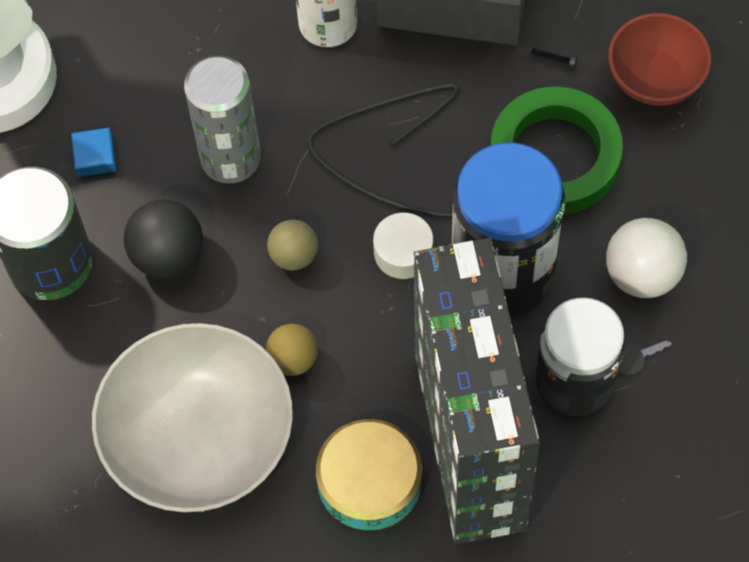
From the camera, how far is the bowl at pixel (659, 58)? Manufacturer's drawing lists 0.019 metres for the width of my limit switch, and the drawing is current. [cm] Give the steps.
Physical span ≈ 8.9 cm
Edges: (608, 59), (710, 59)
Apparent span = 710 - 608 = 102 px
Focal length ≈ 1980 px
Depth = focal length × physical span / apparent span = 1980 × 8.9 / 102 = 172.8 cm
